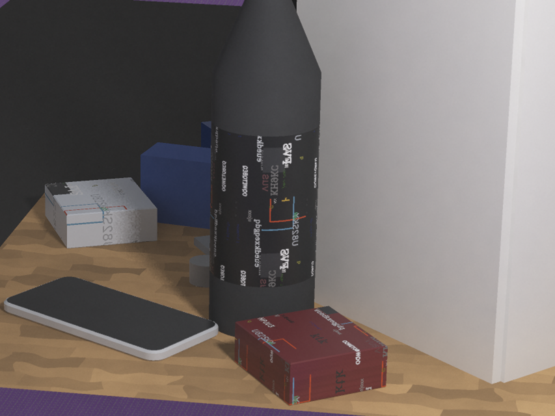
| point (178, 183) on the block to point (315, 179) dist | 0.26 metres |
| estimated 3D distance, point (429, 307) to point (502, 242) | 0.09 metres |
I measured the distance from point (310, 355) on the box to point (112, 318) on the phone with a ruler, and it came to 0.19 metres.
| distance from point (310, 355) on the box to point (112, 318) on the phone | 0.19 metres |
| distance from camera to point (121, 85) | 2.15 metres |
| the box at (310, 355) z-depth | 1.35 metres |
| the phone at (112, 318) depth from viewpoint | 1.47 metres |
